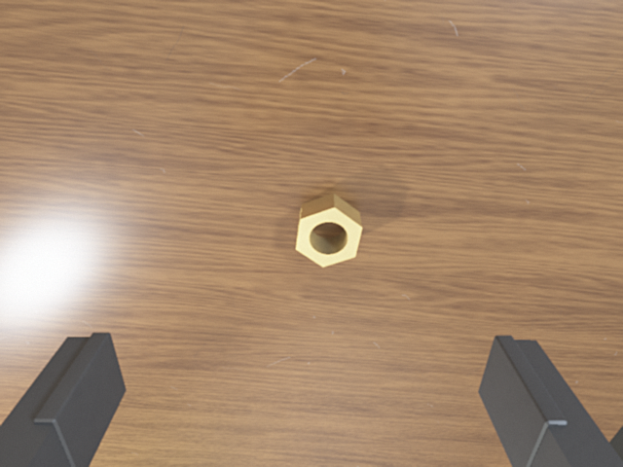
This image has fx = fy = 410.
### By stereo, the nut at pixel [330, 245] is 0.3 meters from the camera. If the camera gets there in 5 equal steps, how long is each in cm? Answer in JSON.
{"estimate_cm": 6}

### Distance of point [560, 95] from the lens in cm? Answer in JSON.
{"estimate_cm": 25.3}

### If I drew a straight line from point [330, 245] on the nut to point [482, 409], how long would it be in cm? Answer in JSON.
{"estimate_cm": 26}

